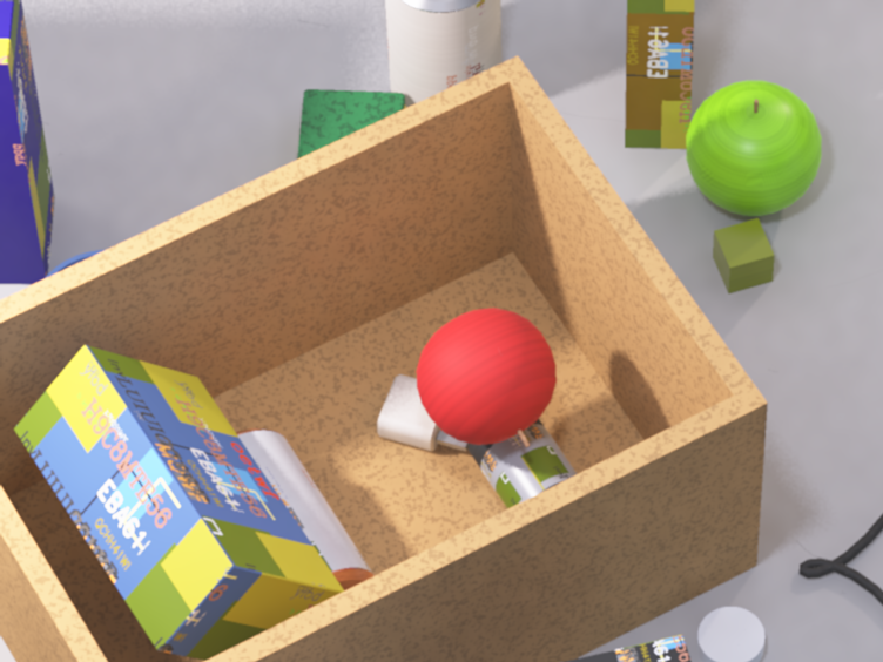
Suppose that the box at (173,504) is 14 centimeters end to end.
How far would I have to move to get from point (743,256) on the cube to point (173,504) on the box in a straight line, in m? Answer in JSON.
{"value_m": 0.32}

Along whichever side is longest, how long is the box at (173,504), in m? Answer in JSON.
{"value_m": 0.14}

